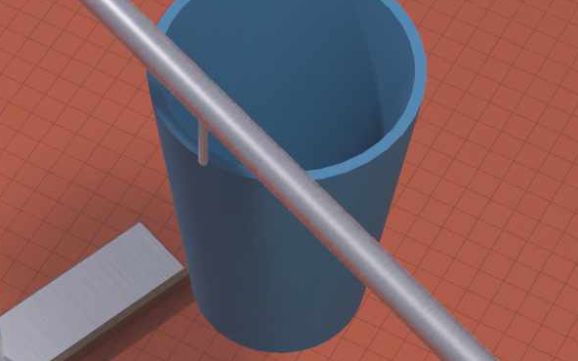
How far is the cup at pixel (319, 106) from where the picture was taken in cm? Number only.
71.6
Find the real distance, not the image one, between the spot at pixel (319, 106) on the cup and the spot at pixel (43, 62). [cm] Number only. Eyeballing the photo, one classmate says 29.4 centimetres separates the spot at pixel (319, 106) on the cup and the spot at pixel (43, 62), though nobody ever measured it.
30.3
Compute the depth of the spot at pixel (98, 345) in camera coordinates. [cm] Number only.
92.3
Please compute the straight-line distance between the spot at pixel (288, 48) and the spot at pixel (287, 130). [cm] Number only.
3.4
